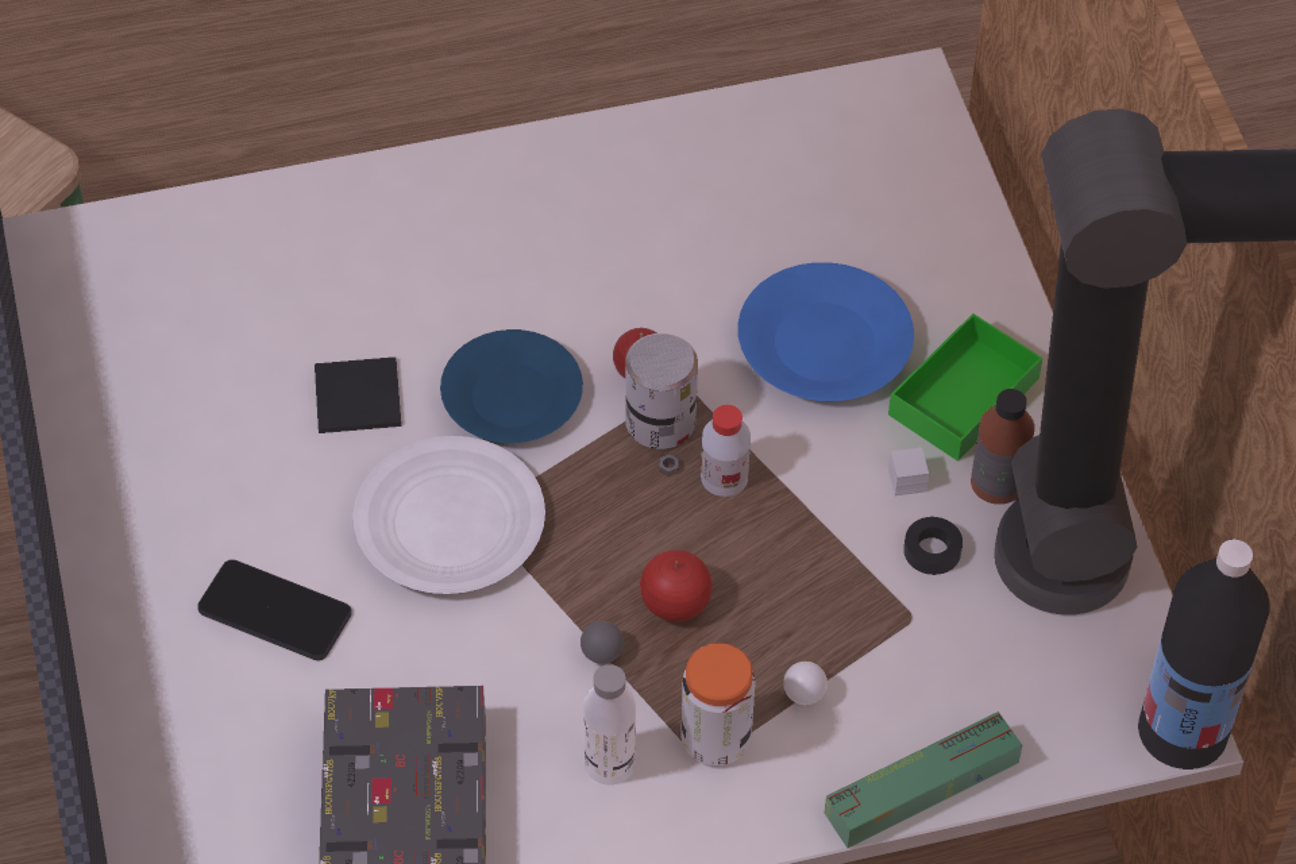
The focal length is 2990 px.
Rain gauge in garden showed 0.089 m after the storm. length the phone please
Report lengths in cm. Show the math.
Distance ≈ 299.6 cm
Edge pixels: (211, 584), (339, 635)
Apparent span = √((339 − 211)² + (635 − 584)²) = 138 px
Physical span = distance × apparent span ÷ focal length = 299.6 × 138 ÷ 2990 = 13.8 cm
